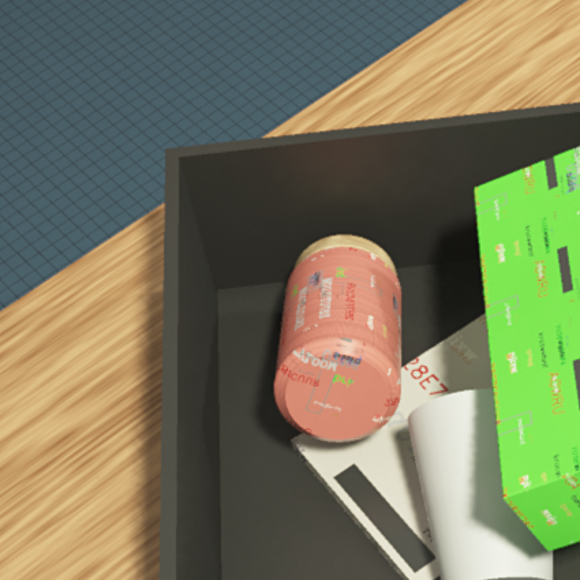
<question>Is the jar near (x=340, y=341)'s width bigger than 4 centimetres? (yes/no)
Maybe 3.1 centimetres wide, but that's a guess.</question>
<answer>Yes.</answer>
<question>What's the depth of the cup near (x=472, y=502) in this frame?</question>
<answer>77.7 centimetres.</answer>
